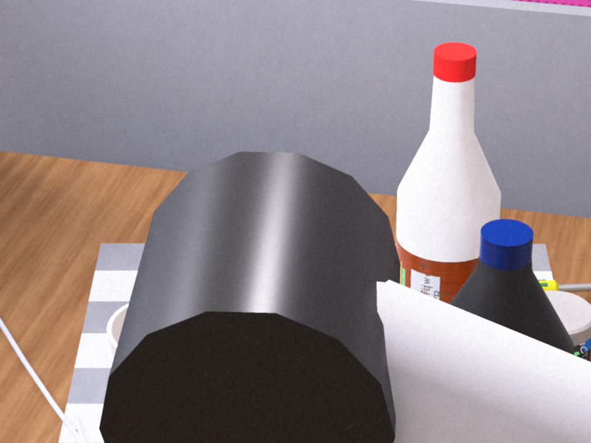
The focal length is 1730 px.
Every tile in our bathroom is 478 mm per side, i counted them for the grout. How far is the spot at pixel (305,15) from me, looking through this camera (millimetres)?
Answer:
1663 mm
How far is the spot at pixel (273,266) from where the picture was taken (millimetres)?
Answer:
613 mm
